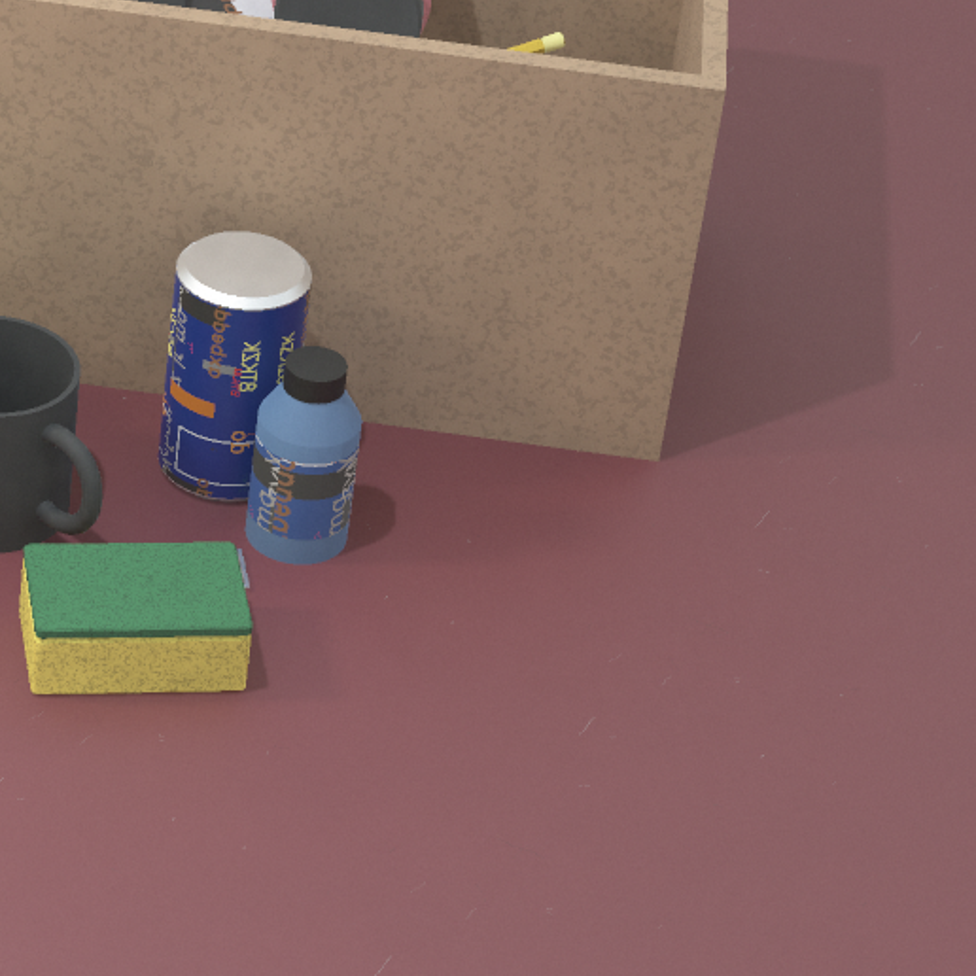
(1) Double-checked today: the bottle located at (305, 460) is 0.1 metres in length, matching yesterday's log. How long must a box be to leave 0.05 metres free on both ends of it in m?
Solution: 0.2
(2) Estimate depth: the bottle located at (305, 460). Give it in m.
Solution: 1.82
